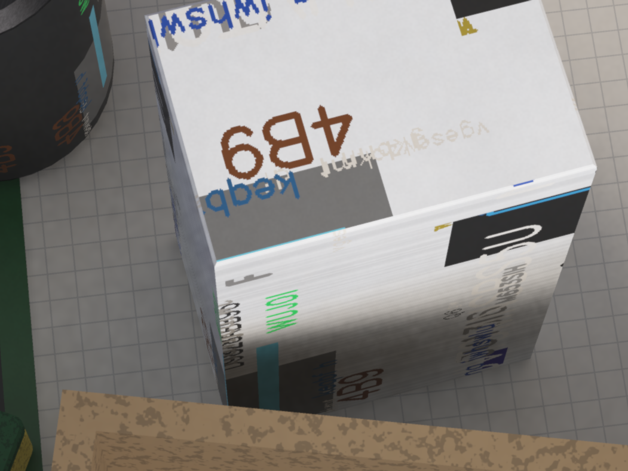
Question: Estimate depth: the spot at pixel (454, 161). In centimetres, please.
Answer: 54.3 cm

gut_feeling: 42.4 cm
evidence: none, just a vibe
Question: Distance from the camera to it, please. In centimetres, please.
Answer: 54.3 cm

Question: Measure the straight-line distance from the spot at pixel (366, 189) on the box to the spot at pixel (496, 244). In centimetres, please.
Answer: 5.1 cm

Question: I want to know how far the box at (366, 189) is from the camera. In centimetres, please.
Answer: 54.1 cm

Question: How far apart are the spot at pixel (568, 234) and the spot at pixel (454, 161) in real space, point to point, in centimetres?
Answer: 5.7 cm

